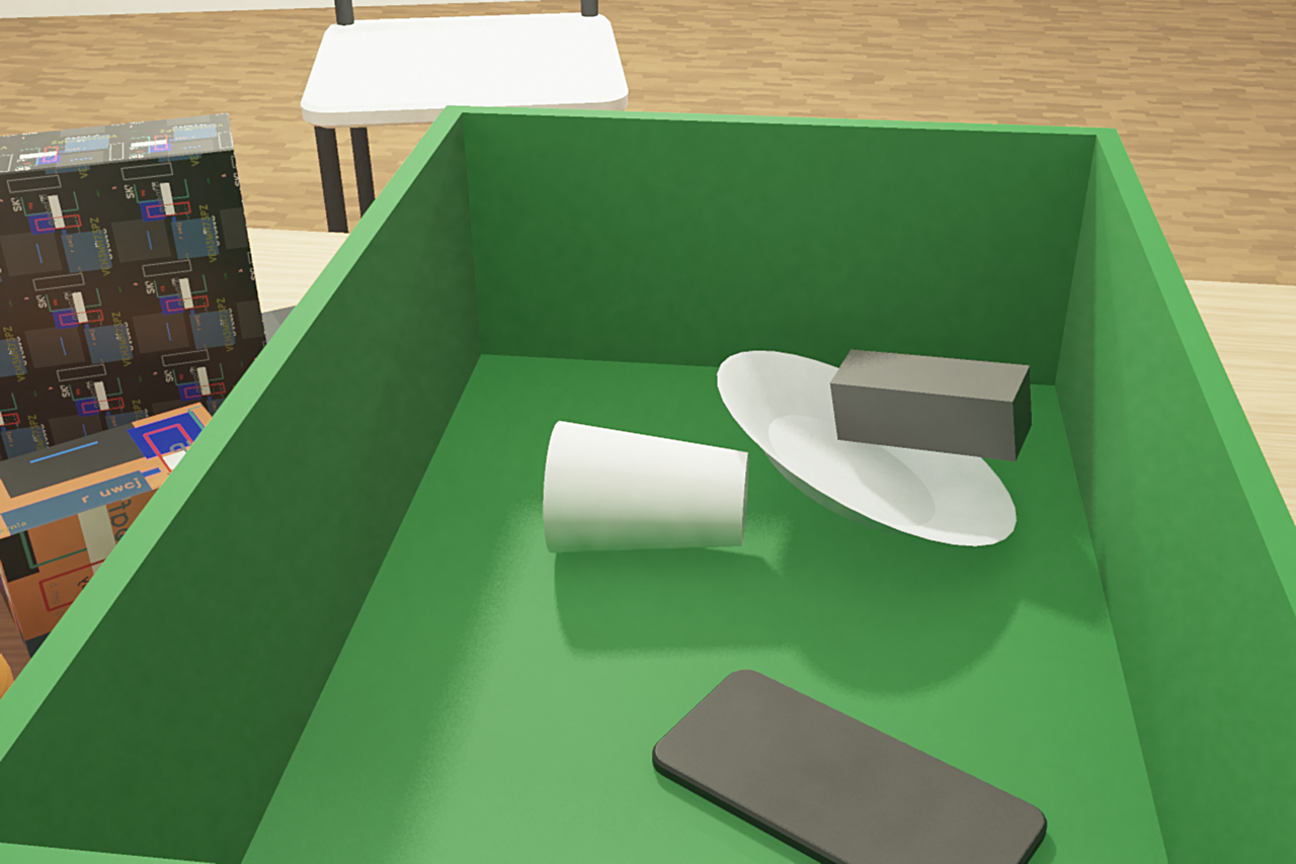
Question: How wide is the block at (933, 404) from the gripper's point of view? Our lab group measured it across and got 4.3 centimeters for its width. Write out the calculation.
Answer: True size = 4.3 cm (your figure)
No estimate is needed, so the answer is 4.3 cm.
